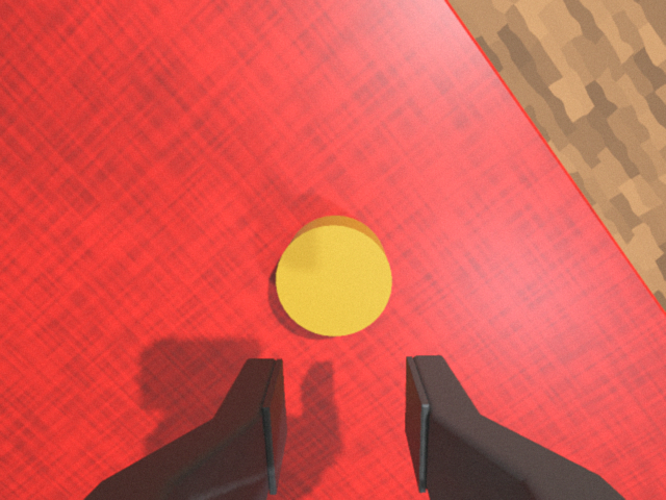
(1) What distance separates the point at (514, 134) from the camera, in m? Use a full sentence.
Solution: Measured from the camera, the point at (514, 134) is 0.187 meters away.
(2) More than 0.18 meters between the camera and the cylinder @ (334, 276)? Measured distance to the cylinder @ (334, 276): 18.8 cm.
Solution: yep
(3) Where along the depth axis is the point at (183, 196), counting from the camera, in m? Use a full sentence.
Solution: The depth of the point at (183, 196) is 0.211 meters.
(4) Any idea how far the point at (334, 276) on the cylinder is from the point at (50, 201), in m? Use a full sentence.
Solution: The vector from the point at (334, 276) on the cylinder to the point at (50, 201) has a length of 0.156 meters.
